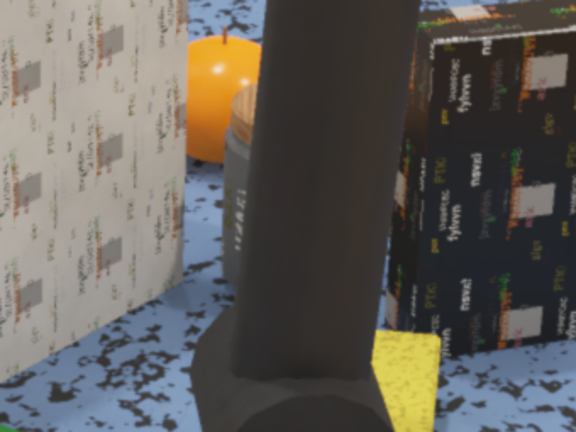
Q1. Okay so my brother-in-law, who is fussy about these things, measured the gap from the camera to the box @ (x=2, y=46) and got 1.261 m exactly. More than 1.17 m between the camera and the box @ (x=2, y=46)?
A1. yes

